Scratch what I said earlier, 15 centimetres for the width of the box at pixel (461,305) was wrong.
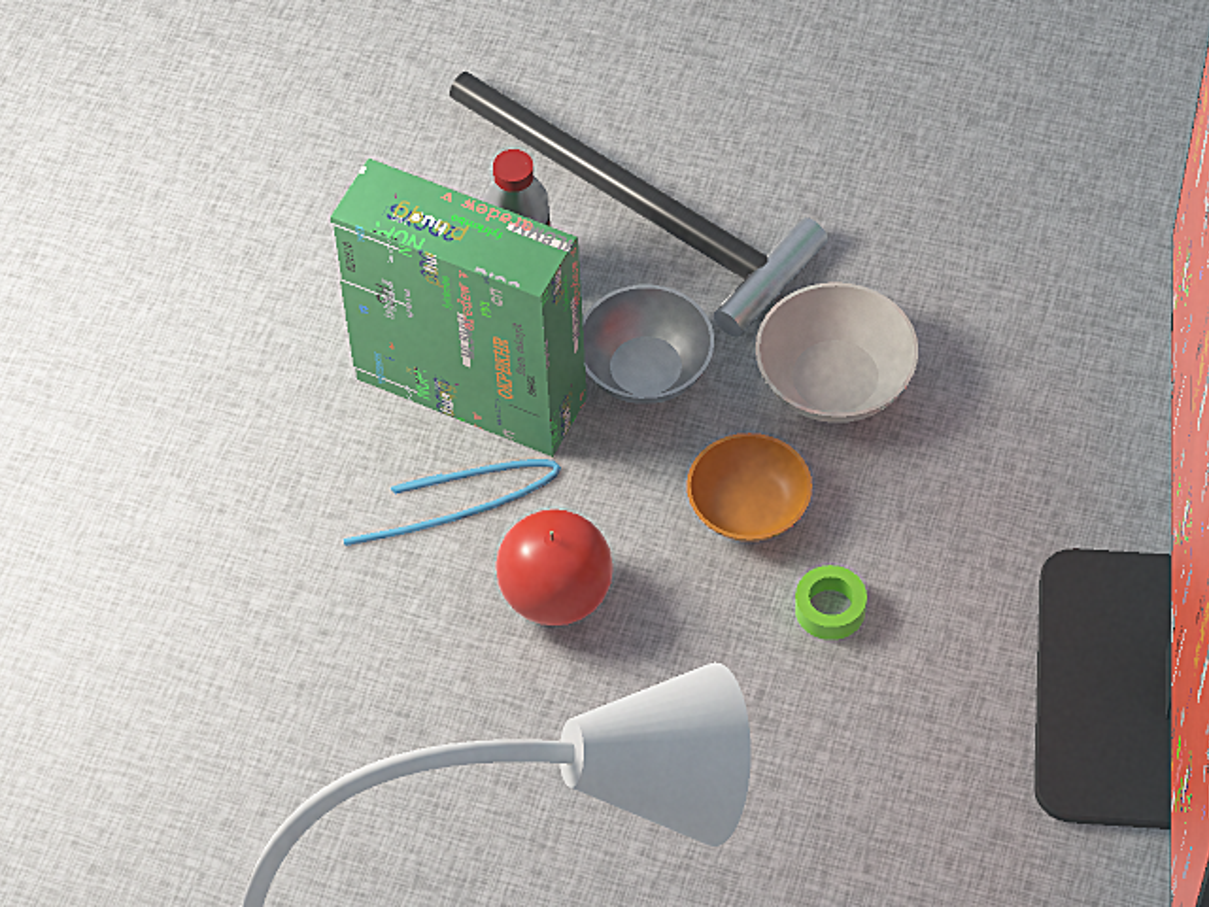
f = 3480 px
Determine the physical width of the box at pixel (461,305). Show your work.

Distance from the camera ≈ 252.1 cm
Edges: (337, 256), (583, 354)
Apparent size = √((583 - 337)² + (354 - 256)²) = 265 px
Physical size = distance from the camera × apparent size / focal length = 252.1 × 265 / 3480 = 19.2 cm
